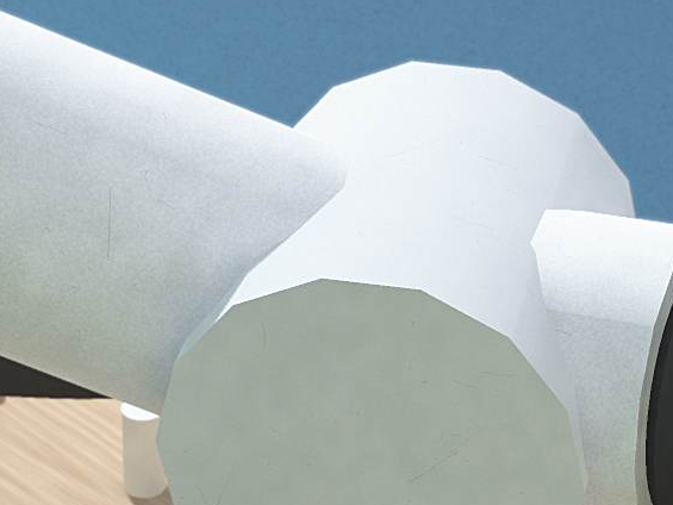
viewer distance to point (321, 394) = 69.4 centimeters.
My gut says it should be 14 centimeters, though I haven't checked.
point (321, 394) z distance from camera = 69.4 centimeters.
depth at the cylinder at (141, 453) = 129.9 centimeters.
